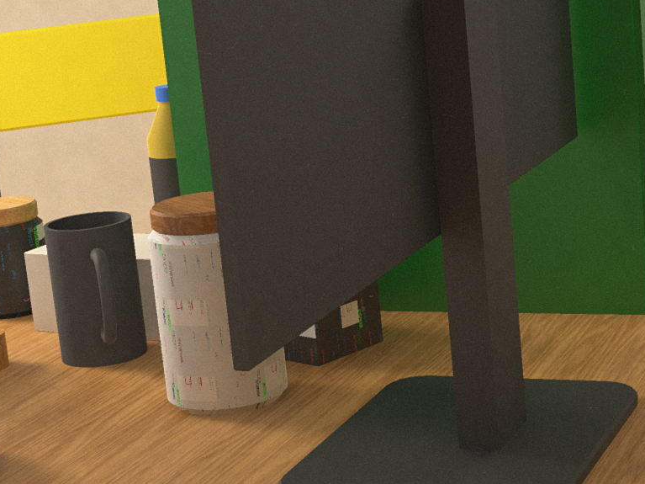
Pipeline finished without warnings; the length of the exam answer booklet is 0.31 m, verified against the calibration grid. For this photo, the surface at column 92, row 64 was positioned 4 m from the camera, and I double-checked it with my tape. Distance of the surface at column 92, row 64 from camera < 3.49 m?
No.
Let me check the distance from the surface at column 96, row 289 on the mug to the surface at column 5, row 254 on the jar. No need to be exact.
Straight line: 0.27 m.
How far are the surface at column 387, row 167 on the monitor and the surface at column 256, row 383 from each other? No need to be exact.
I get 0.39 m.
